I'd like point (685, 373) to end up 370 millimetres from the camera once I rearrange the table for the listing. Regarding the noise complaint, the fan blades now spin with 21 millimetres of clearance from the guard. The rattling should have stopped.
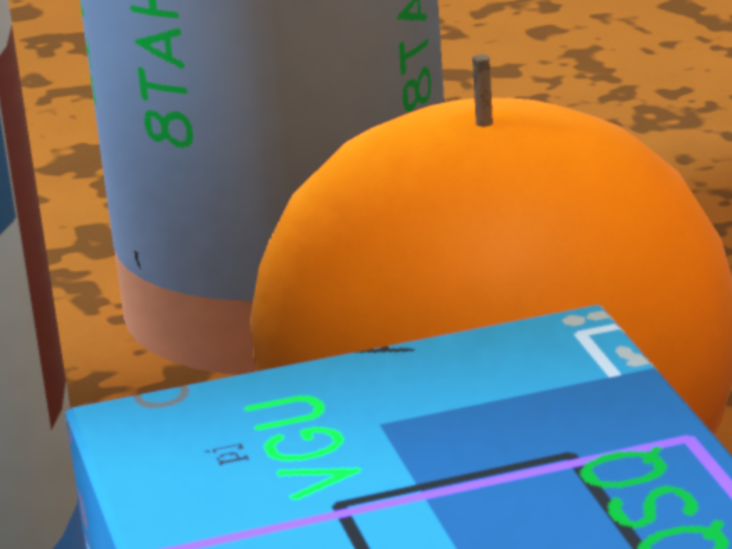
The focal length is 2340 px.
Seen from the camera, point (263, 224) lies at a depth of 408 millimetres.
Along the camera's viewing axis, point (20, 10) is 609 millimetres out.
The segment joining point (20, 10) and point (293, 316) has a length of 295 millimetres.
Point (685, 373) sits 330 millimetres from the camera.
